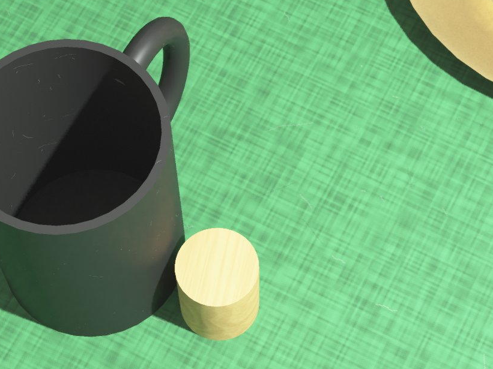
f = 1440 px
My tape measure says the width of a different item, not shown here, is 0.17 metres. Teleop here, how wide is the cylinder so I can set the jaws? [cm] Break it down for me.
Depth: about 50.4 cm
Edge pixels: (177, 285), (258, 282)
Size in pixels = sqrt((258 - 177)^2 + (285 - 282)^2) = 81 px
Physical size = depth * size in pixels / focal length = 50.4 * 81 / 1440 = 2.8 cm
